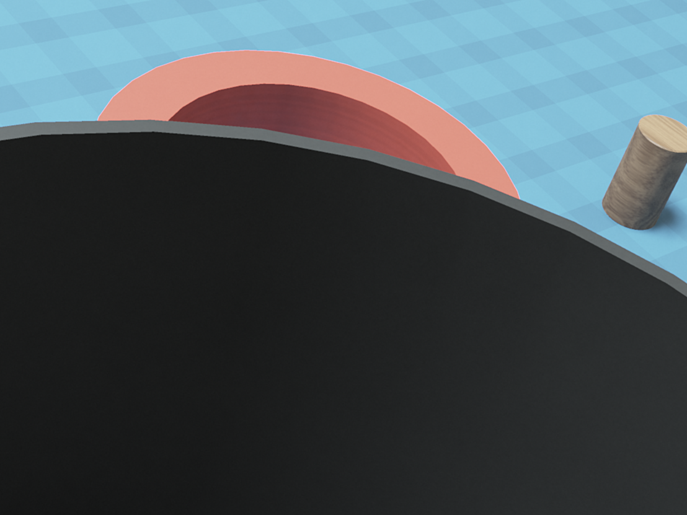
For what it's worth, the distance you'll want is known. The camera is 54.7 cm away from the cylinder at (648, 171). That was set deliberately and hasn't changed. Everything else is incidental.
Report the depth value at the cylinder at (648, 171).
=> 54.7 cm
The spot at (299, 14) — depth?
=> around 63.3 cm
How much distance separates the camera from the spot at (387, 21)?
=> around 64.8 cm
